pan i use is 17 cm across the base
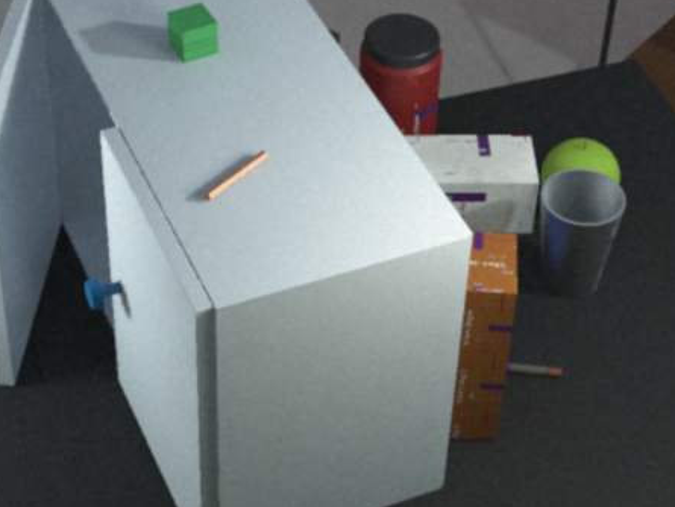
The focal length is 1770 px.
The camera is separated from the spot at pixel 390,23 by 178 cm.
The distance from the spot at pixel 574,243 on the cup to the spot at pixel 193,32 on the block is 42 cm.
